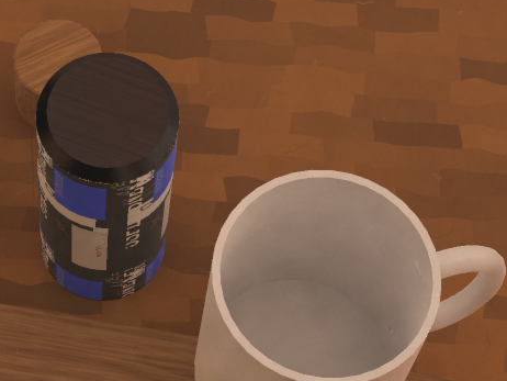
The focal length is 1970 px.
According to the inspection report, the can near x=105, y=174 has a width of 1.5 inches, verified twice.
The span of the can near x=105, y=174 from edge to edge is 1.5 inches.
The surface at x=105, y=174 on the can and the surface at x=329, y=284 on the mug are 4.6 inches apart.
